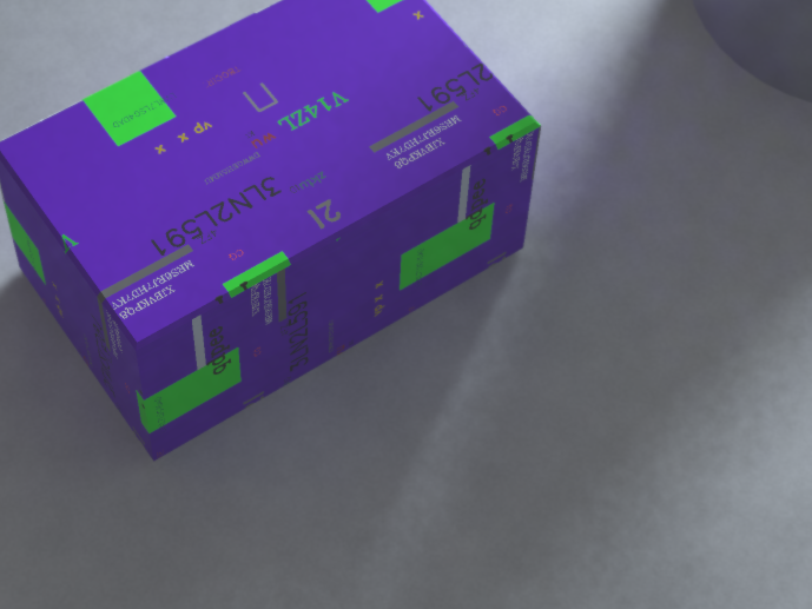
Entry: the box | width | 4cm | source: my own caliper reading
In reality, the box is 4cm wide.
